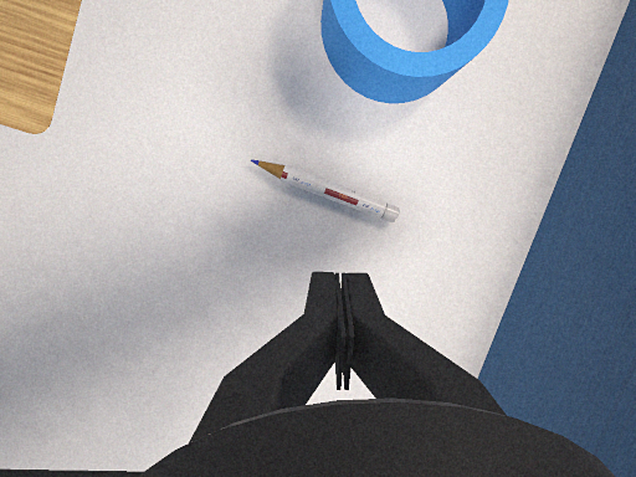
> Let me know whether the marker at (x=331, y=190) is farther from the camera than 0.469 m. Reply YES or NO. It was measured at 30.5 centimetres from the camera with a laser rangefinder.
NO
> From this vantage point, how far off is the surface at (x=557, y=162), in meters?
0.335 m
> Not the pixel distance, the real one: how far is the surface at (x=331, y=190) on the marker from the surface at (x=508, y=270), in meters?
0.207 m
